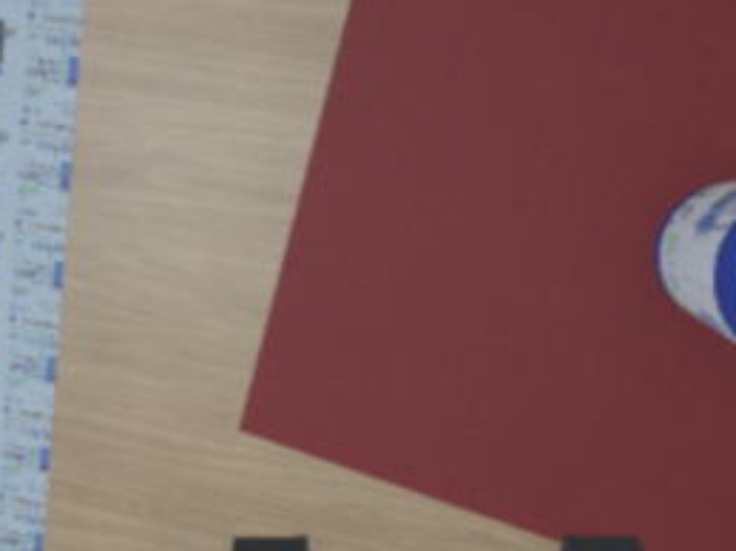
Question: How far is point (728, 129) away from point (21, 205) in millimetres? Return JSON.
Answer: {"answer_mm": 1331}

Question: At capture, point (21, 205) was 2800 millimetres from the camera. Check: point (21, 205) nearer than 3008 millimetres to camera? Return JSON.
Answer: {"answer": true}

